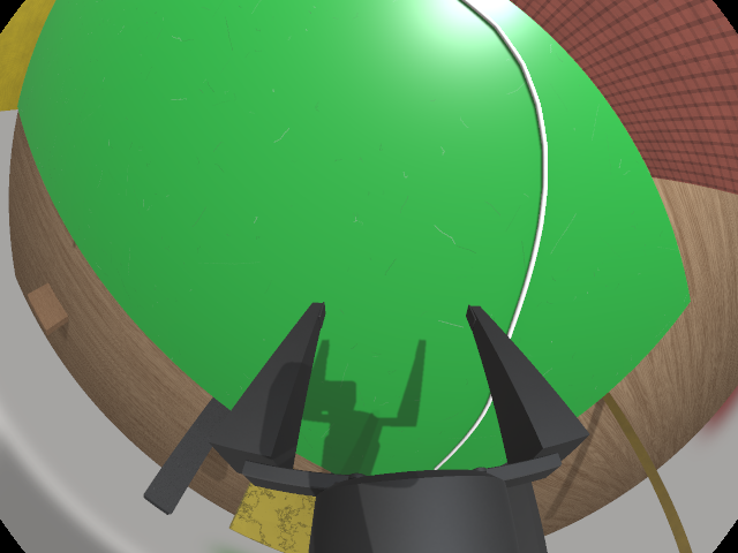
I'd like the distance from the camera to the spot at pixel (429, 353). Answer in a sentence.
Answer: The distance between the lens and the spot at pixel (429, 353) is 273 mm.
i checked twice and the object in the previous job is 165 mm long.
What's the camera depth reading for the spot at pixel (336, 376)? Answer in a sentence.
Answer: The spot at pixel (336, 376) has a depth from the camera of 300 mm.
